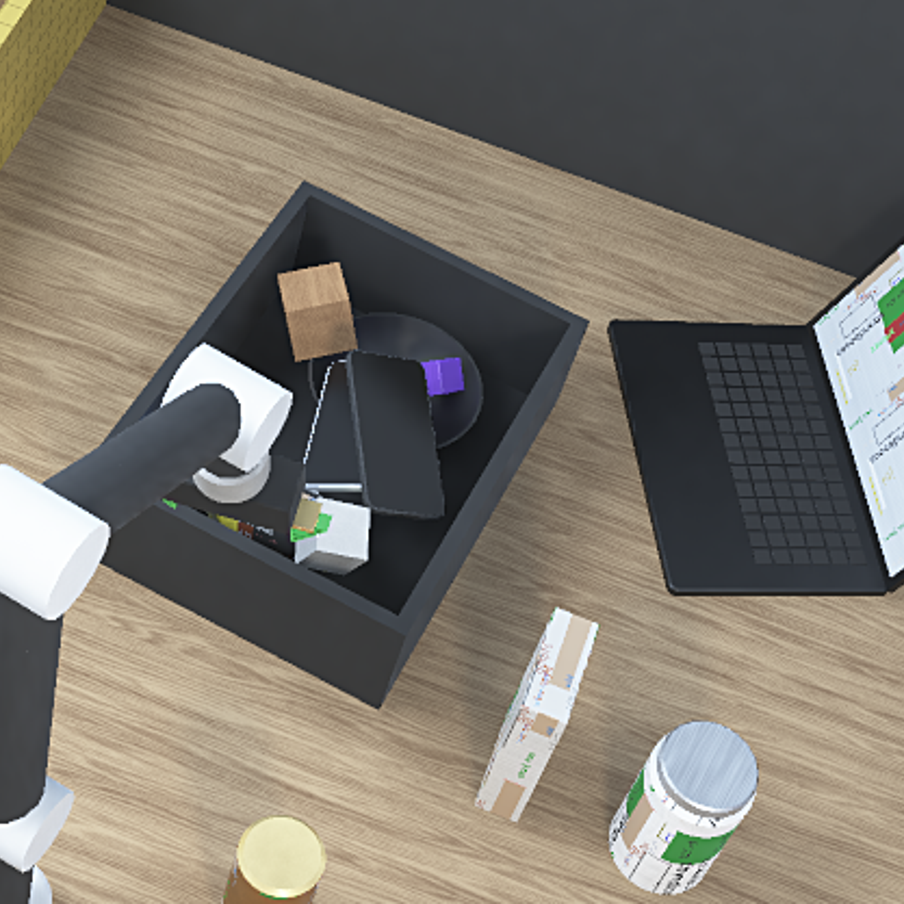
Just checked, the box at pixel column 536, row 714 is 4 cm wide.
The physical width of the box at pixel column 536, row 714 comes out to 4 cm.
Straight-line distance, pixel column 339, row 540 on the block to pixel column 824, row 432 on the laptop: 53 cm.
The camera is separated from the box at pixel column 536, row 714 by 152 cm.
